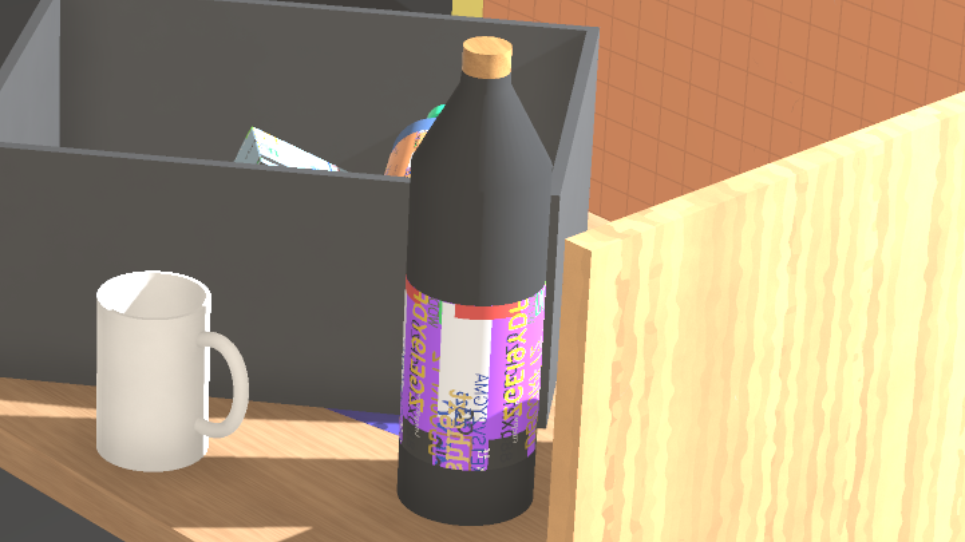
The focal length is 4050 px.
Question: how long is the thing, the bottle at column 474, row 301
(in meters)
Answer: Somewhere around 0.32m.

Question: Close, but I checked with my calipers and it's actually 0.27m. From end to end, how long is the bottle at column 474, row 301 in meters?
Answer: 0.27m, as you mentioned.

